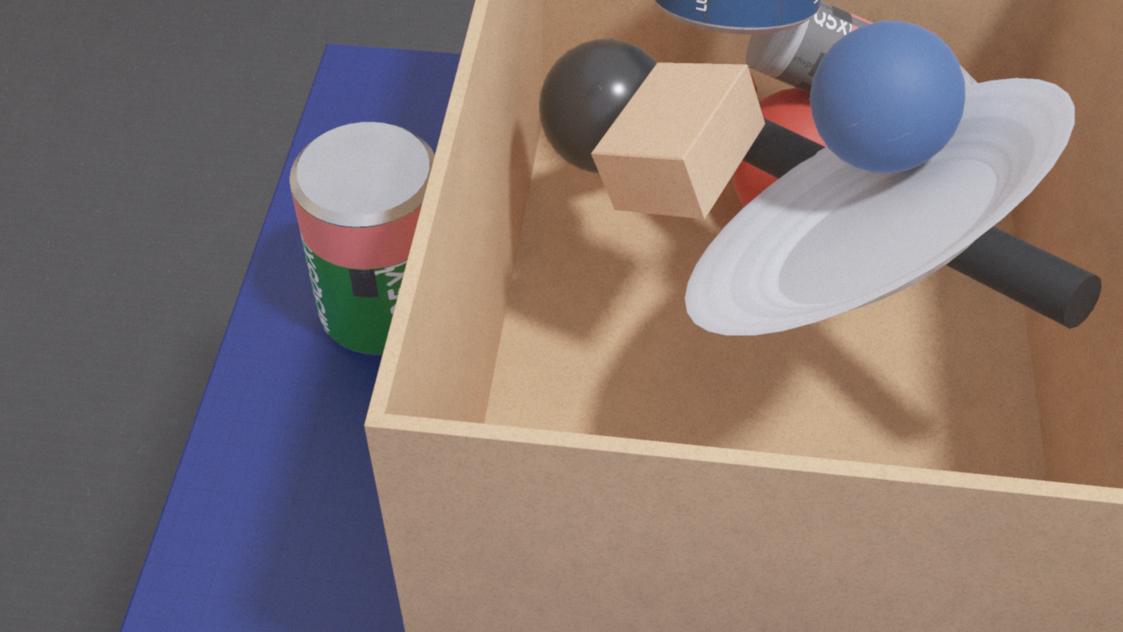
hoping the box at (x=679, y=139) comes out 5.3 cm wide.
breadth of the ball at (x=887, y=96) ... 6.5 cm.
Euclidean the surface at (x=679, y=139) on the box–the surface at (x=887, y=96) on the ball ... 8.9 cm.
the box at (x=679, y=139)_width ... 5.7 cm.
